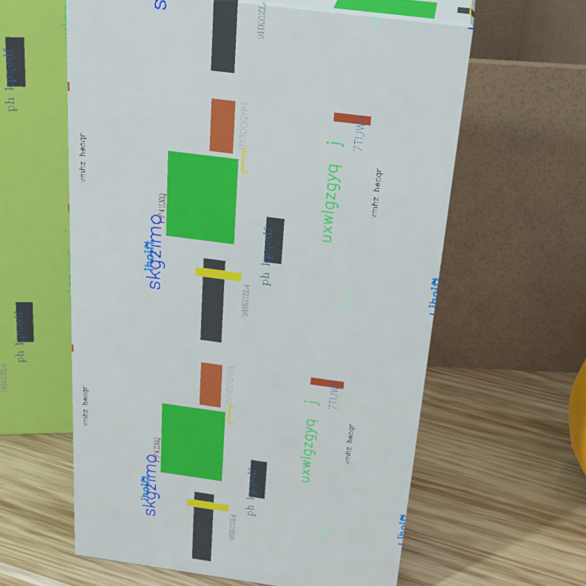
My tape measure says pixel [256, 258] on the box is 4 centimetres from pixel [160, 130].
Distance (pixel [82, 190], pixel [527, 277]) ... 20.4 centimetres
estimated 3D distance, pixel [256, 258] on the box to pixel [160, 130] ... 4 centimetres
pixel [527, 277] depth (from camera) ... 45.8 centimetres
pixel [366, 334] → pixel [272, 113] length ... 6.2 centimetres
